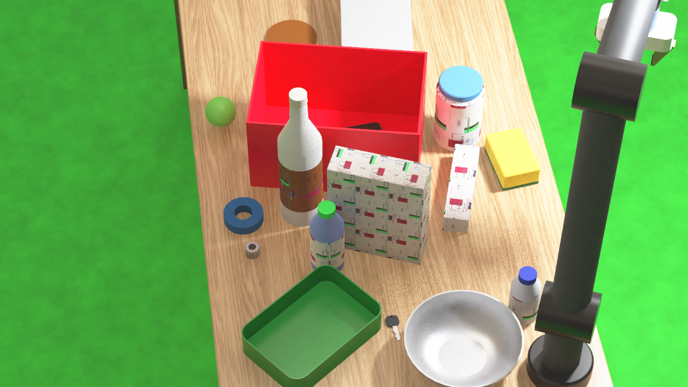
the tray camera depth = 2.87 meters
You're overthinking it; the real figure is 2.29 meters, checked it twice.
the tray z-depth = 2.29 meters
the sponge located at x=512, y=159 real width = 0.06 meters
